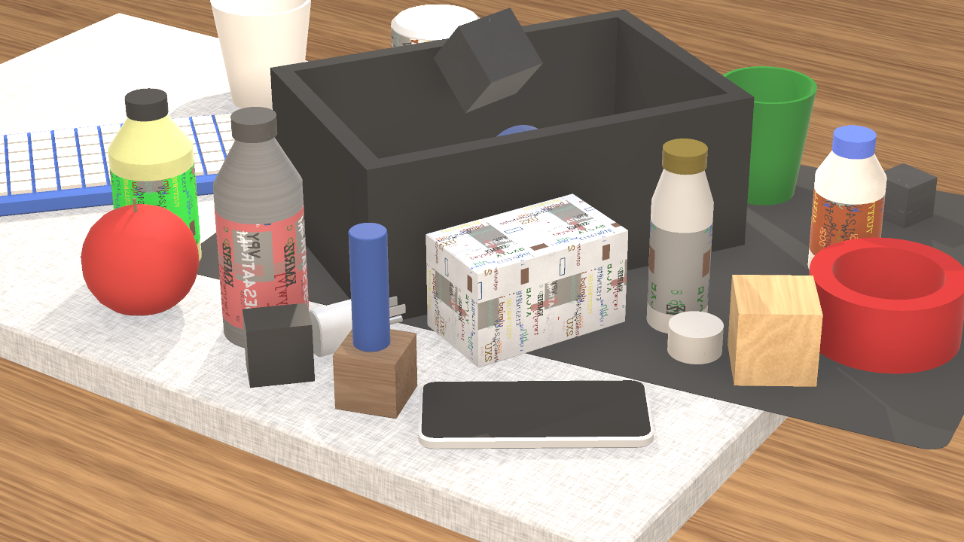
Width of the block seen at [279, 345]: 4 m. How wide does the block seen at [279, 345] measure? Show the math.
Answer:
4 m can't be right, so I'll go by the picture.
Depth ~ 128.4 cm
Opposite edges: (245, 348), (312, 342)
Size in pixels = sqrt((312 - 245)**2 + (348 - 342)**2) = 67 px
Focal length ~ 1960 px
Physical size = depth * size in pixels / focal length = 128.4 * 67 / 1960 = 4.4 cm
